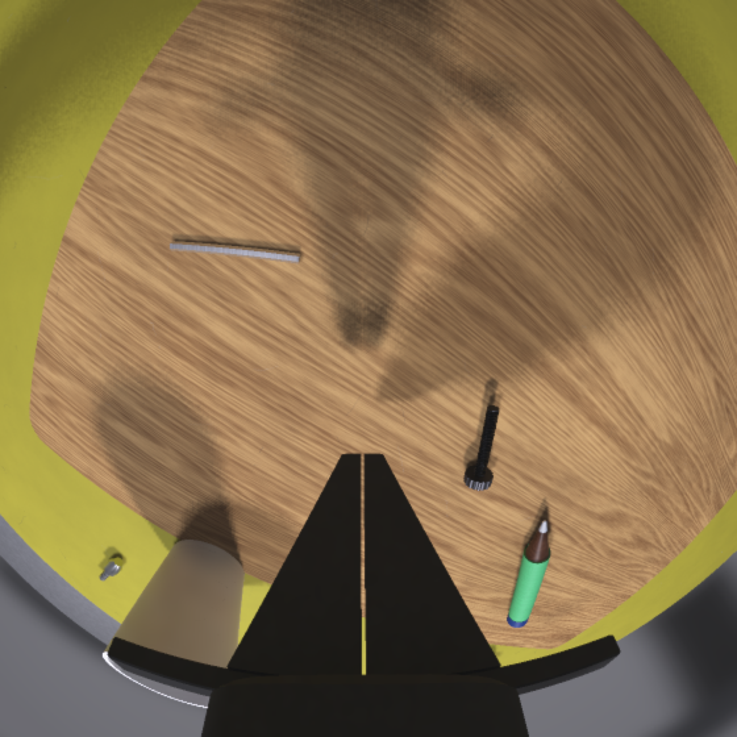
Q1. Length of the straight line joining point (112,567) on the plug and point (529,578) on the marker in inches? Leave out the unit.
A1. 11.8

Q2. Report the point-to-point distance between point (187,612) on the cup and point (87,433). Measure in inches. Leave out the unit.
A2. 4.5

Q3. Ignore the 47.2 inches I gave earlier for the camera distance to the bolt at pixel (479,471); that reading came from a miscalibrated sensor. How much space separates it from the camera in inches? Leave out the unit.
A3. 6.2

